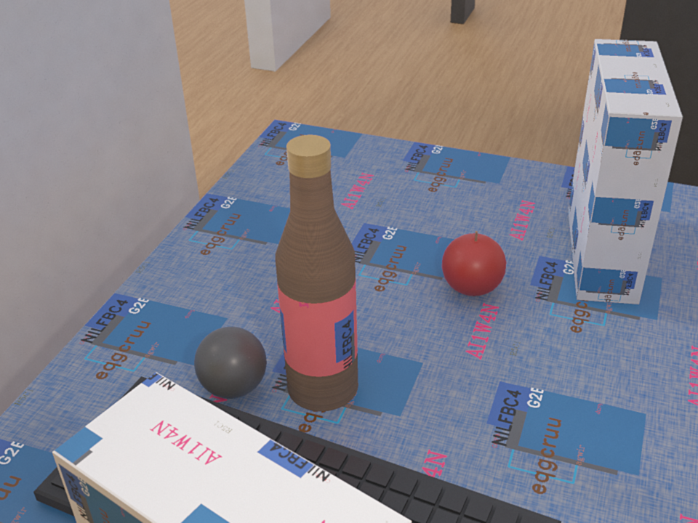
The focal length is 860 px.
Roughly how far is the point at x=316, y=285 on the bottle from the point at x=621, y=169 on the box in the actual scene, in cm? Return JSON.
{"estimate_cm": 28.7}
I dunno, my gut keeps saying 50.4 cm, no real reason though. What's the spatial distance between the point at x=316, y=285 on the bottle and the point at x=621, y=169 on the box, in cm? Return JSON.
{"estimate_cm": 28.7}
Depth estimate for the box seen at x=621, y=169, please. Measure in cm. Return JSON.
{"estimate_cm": 71.9}
